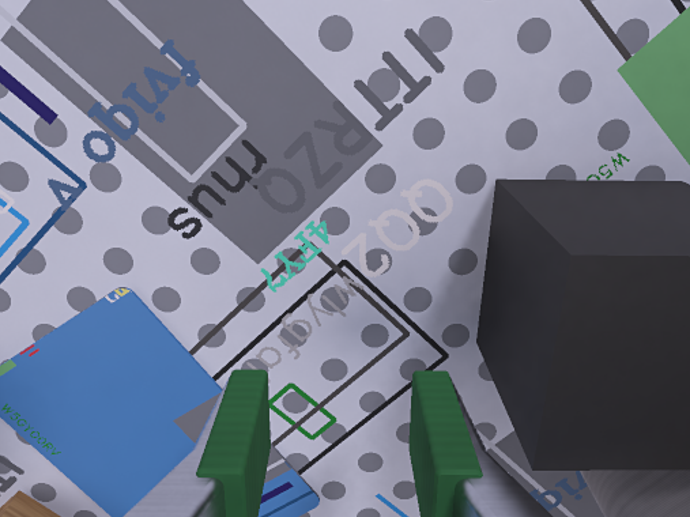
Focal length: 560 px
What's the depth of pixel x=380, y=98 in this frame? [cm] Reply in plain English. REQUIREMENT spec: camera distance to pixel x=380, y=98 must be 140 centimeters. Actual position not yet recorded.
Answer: Along the camera's viewing axis, pixel x=380, y=98 is 12 cm out.
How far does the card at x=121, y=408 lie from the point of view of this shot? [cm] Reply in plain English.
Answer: The camera sees the card at x=121, y=408 at a depth of 15.1 cm.
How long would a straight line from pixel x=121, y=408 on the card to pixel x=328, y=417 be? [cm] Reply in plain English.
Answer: A string stretched from pixel x=121, y=408 on the card to pixel x=328, y=417 would measure 5.5 cm.
